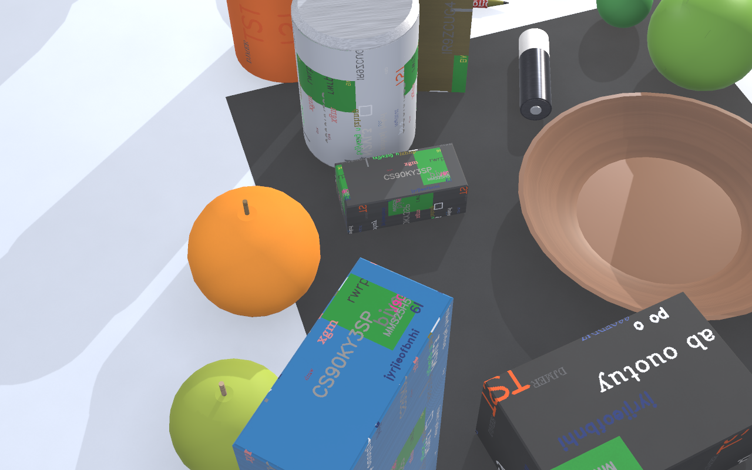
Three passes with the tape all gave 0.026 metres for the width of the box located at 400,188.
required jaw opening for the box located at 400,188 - 0.026 metres
